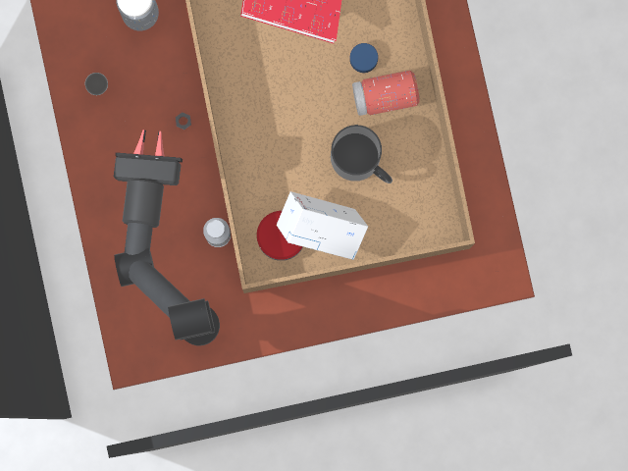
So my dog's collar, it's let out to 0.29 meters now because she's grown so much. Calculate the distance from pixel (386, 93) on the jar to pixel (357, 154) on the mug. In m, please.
0.12 meters
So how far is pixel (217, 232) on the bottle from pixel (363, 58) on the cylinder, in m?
0.41 meters
